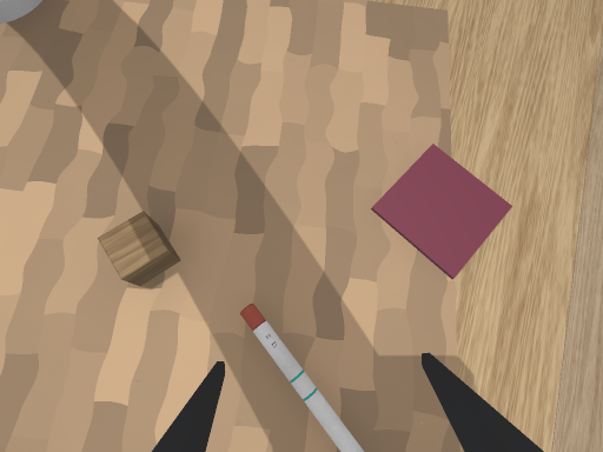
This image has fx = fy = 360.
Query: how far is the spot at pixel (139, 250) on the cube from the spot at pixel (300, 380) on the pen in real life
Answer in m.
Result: 0.125
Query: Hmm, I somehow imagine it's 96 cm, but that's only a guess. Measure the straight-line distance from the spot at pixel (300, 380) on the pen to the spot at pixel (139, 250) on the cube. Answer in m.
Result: 0.125
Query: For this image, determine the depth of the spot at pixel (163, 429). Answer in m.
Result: 0.213
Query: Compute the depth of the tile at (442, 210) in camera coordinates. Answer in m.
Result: 0.26
